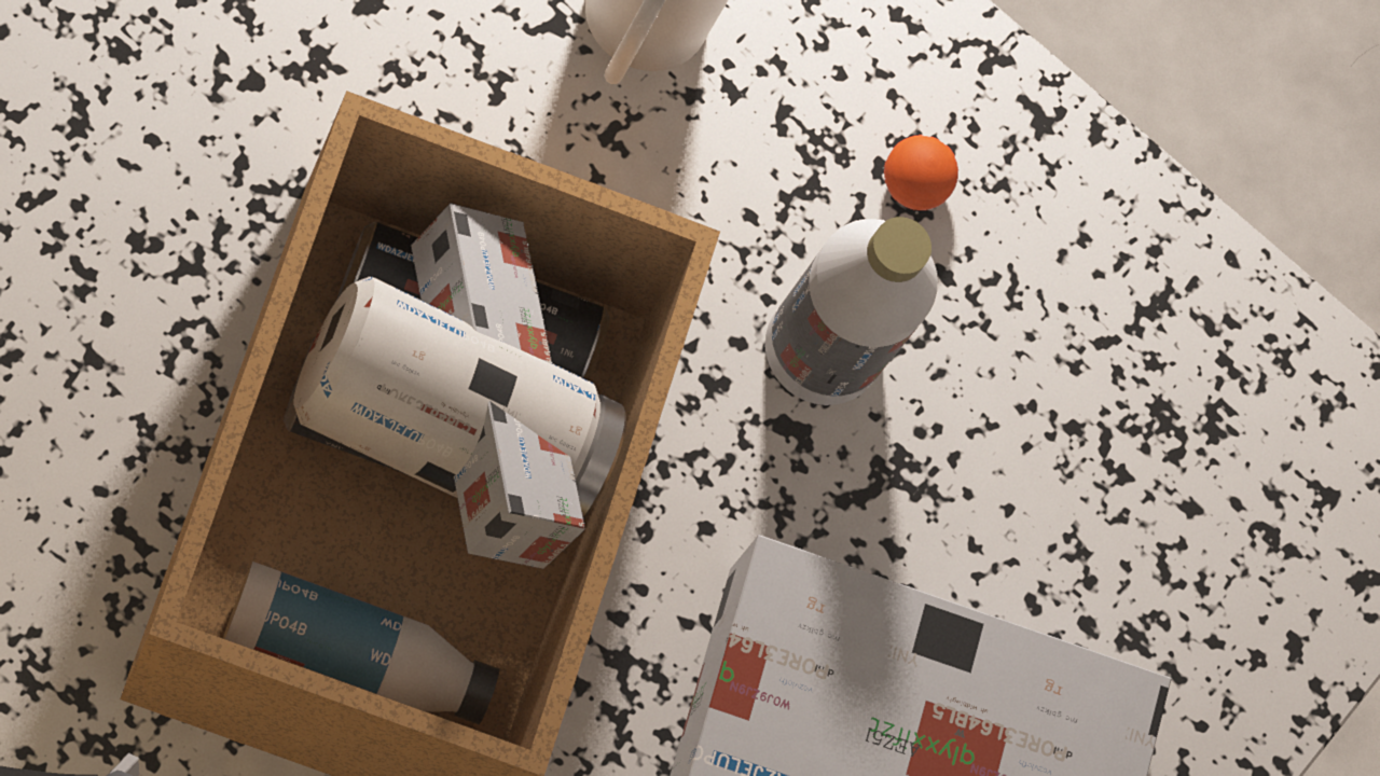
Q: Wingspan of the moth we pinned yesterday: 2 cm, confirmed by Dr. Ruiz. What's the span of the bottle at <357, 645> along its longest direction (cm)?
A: 14
